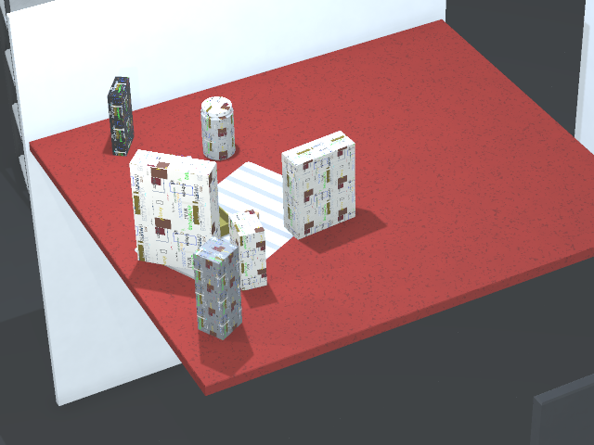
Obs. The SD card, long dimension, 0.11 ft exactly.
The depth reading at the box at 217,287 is 14 ft.
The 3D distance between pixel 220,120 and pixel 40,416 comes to 4 ft.
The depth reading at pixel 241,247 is 15 ft.
